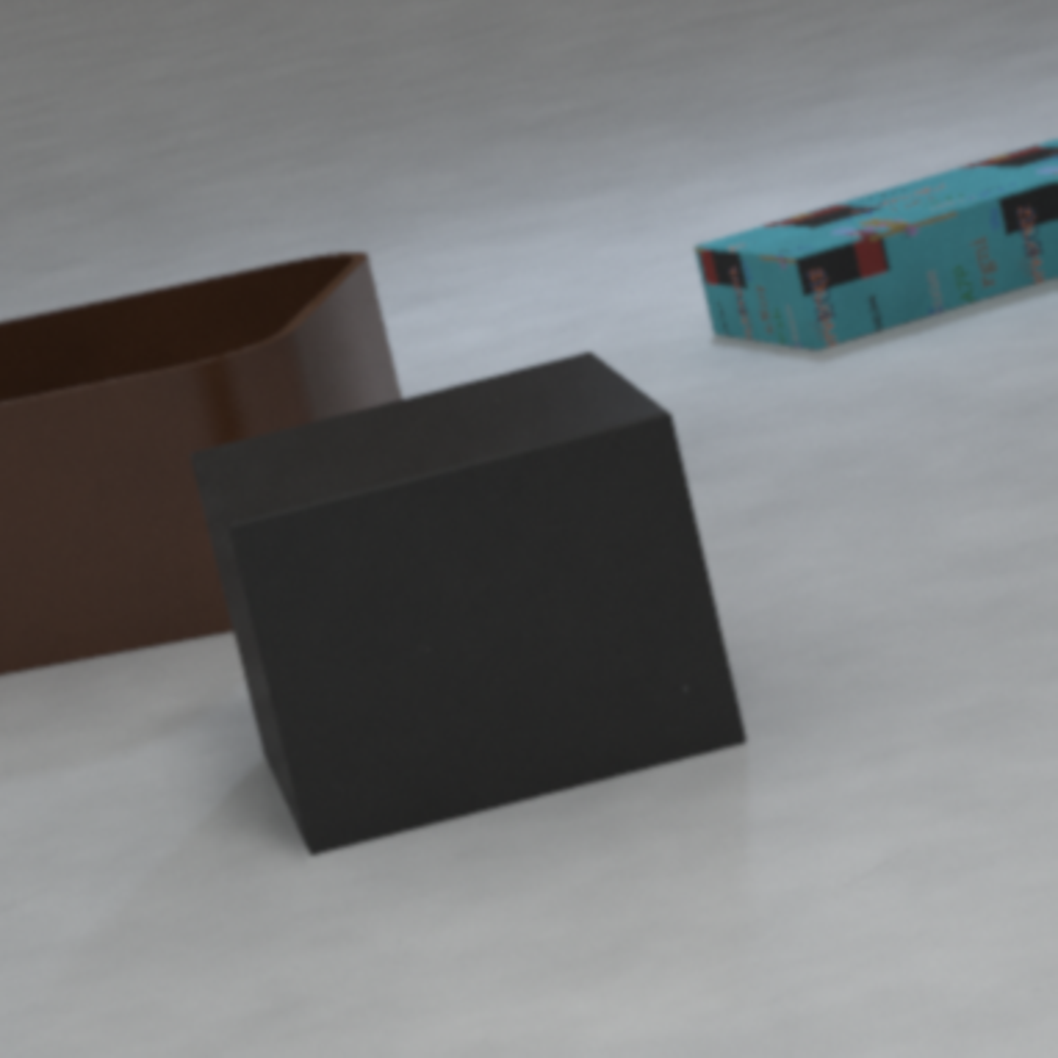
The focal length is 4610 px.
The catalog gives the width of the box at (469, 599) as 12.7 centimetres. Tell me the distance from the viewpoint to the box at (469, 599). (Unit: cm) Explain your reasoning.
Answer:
Real span = 12.7 cm, as given
Edges: (241, 657), (700, 539)
Span in the image = sqrt((700 - 241)^2 + (657 - 539)^2) = 474 px
Distance = focal length * real span / span in the image = 4610 * 12.7 / 474 = 123.5 cm
